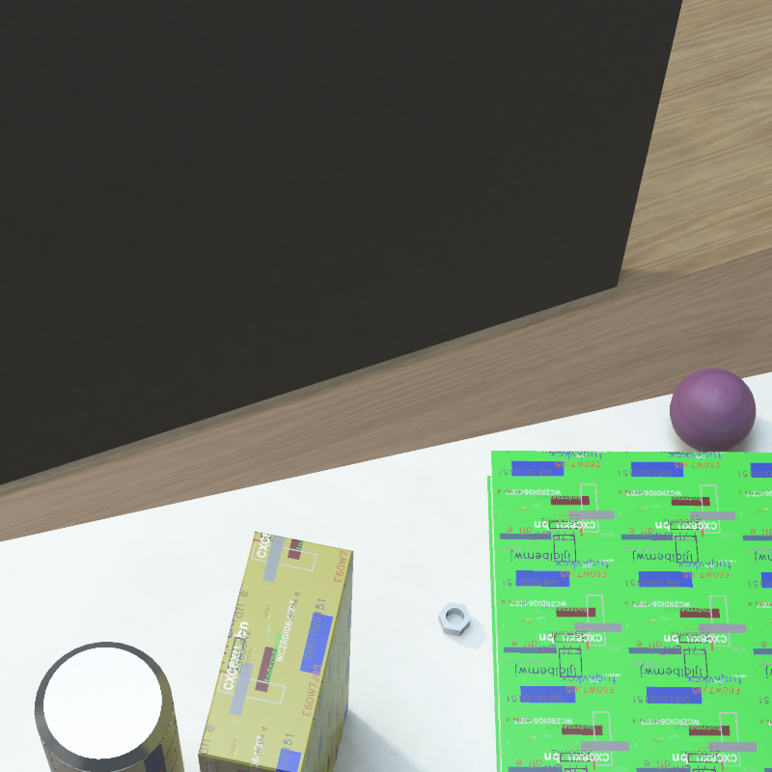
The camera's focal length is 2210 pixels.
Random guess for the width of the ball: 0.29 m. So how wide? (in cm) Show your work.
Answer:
Distance from the camera ≈ 102.0 cm
Edges: (670, 408), (754, 411)
Size in the image = √((754 − 670)² + (411 − 408)²) = 84 px
Actual size = distance from the camera × size in the image ÷ focal length = 102.0 × 84 ÷ 2210 = 3.9 cm
